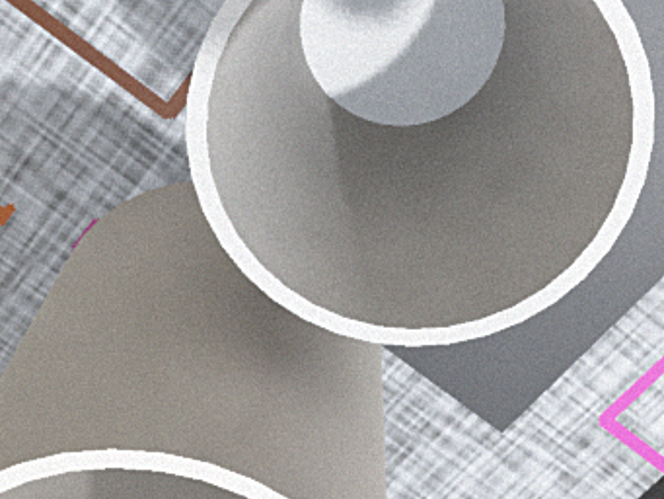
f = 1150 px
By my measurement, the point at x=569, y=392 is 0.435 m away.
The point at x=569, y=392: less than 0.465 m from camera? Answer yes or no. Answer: yes
